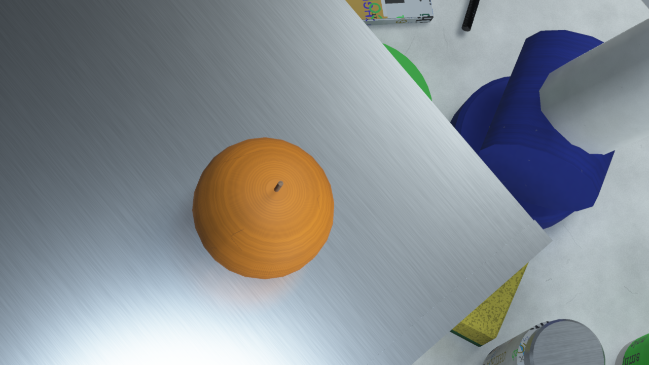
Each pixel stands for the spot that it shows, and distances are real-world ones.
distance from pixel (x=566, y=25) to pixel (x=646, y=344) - 288 mm
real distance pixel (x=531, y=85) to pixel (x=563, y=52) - 34 mm
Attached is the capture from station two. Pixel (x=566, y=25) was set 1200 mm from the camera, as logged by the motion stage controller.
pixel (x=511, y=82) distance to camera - 1060 mm
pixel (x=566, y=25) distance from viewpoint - 1200 mm
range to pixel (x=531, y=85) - 1037 mm
